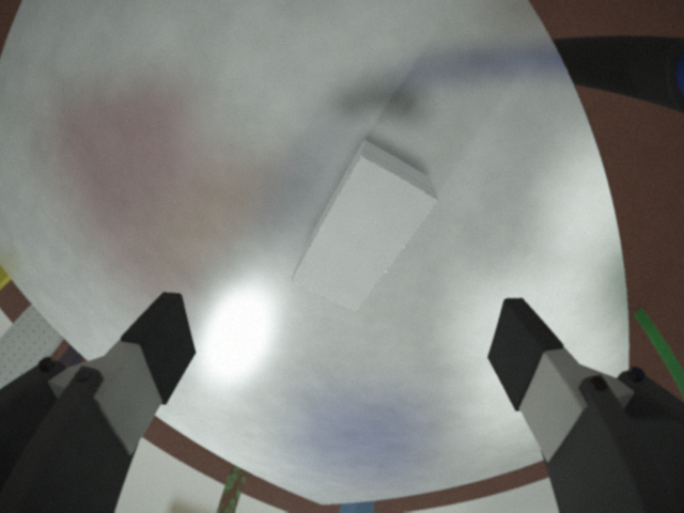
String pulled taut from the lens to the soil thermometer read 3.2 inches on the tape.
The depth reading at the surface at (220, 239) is 15 inches.
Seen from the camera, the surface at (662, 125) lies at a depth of 33 inches.
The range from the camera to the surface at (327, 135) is 12 inches.
